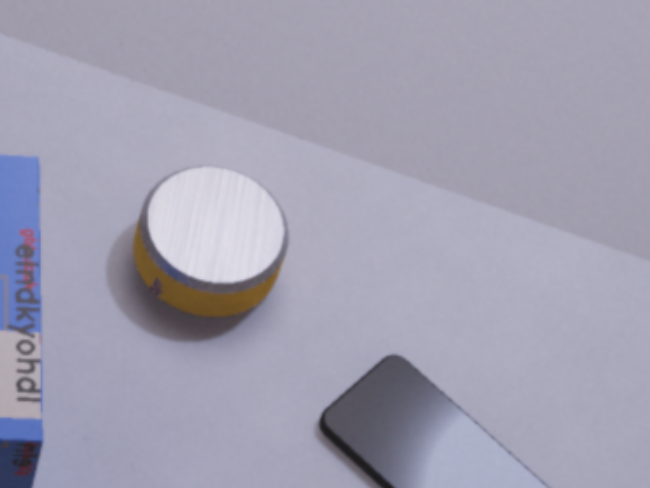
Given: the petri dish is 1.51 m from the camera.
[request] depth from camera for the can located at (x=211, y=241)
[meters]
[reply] 1.382 m
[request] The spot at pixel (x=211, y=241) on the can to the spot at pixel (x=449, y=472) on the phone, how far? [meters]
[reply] 0.184 m
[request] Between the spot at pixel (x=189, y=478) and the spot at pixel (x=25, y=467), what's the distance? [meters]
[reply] 0.214 m
